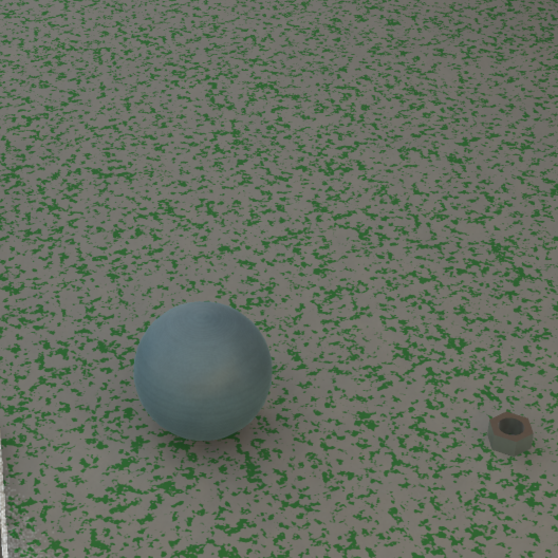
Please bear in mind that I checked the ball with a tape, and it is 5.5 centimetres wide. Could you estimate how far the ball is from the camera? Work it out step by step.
Actual size ≈ 5.5 cm (as stated)
Edges: (133, 370), (271, 370)
Apparent size = 271 - 133 = 138 px
Focal length ≈ 1510 px
Distance = focal length × actual size / apparent size = 1510 × 5.5 / 138 = 60.2 cm
